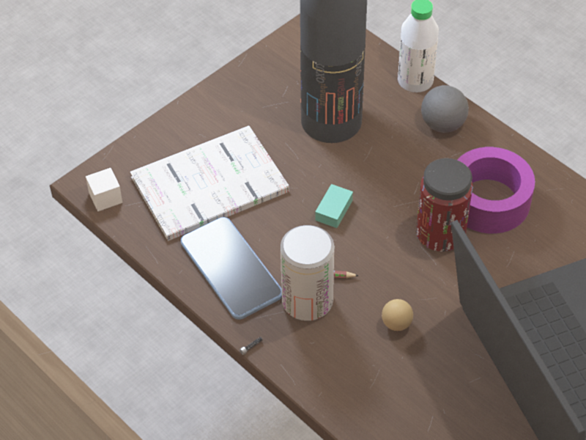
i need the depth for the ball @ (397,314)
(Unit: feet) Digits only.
5.4
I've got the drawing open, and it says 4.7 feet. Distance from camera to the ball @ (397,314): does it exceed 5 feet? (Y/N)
N
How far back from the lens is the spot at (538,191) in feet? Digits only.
5.2
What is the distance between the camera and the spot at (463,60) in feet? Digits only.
8.5
